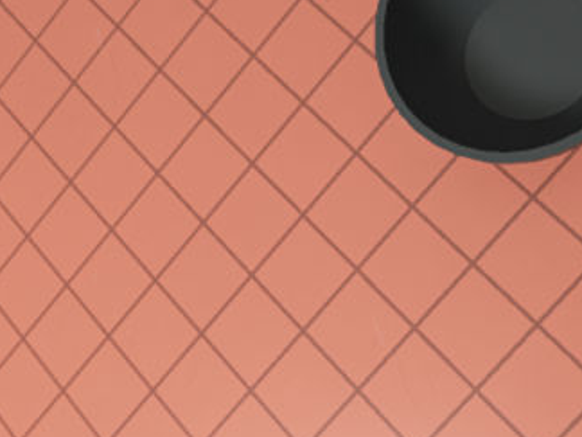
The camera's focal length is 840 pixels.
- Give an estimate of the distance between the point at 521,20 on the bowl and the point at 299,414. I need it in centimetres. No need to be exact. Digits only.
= 15
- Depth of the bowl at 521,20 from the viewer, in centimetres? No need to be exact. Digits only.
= 27
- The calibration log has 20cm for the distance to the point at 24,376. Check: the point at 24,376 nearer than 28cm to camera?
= yes
